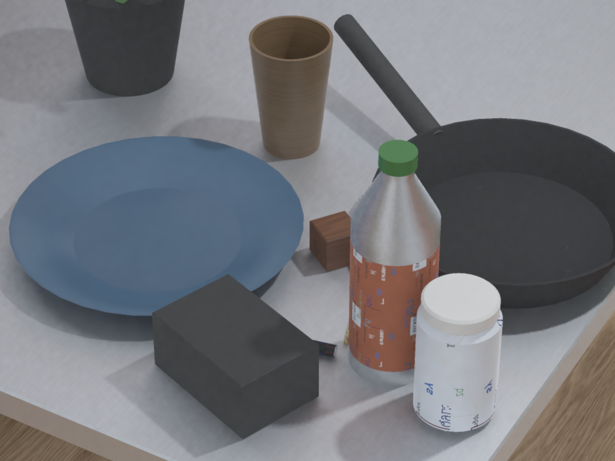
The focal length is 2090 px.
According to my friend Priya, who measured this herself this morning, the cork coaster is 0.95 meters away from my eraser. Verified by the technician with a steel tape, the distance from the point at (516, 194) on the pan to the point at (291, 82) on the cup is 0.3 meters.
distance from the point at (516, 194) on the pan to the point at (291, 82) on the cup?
0.3 meters
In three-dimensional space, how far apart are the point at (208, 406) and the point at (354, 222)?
0.25 meters
